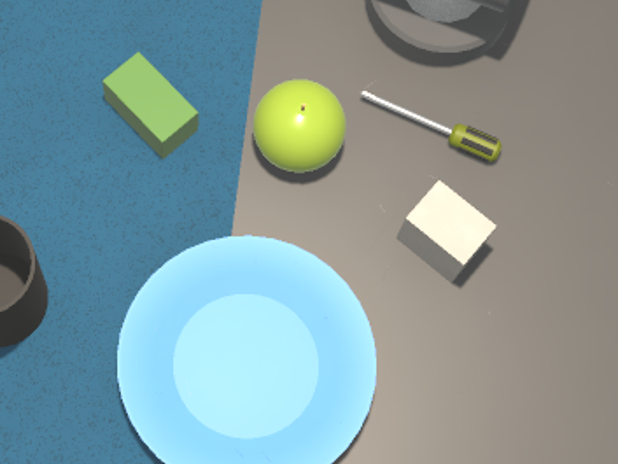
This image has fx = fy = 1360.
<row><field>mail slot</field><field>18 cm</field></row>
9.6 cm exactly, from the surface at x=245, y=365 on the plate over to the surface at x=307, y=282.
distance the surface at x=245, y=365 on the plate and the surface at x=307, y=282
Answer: It's 9.6 cm.
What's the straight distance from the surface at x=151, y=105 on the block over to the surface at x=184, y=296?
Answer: I get 18.6 cm.
